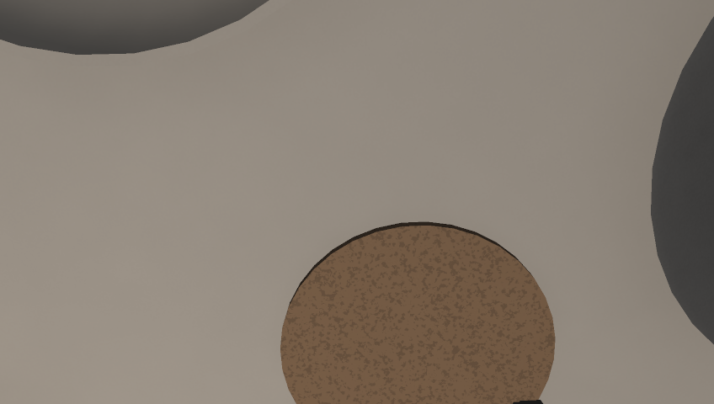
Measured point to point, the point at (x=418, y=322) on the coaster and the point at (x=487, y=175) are 6.1 cm apart.
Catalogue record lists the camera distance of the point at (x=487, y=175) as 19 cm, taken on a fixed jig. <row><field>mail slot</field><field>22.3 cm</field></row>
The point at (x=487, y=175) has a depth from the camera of 19 cm.
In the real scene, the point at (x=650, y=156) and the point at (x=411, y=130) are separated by 8.6 cm, point to point.
